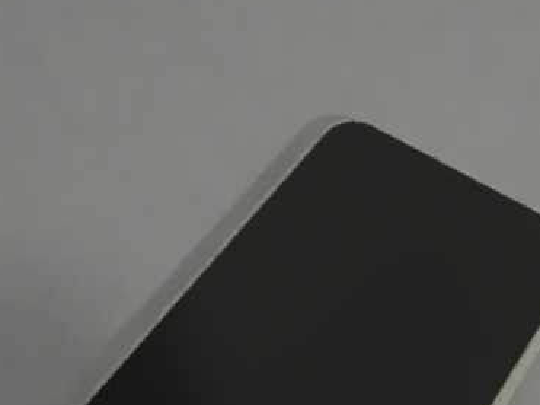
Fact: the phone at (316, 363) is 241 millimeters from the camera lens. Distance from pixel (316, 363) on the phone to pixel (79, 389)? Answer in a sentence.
From pixel (316, 363) on the phone to pixel (79, 389) it is 68 millimeters.
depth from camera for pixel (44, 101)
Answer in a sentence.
Pixel (44, 101) sits 316 millimeters from the camera.
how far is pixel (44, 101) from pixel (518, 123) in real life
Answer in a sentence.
Going straight from pixel (518, 123) to pixel (44, 101) covers 164 millimeters.
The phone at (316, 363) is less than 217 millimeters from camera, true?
nope
